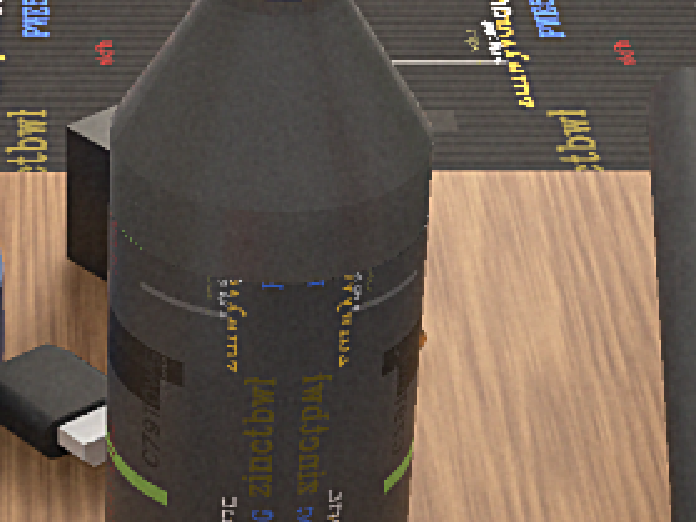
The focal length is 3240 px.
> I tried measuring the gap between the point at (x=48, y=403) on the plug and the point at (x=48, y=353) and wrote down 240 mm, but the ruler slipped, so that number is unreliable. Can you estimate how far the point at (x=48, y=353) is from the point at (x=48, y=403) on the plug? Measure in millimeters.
22
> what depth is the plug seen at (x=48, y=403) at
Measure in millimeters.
751
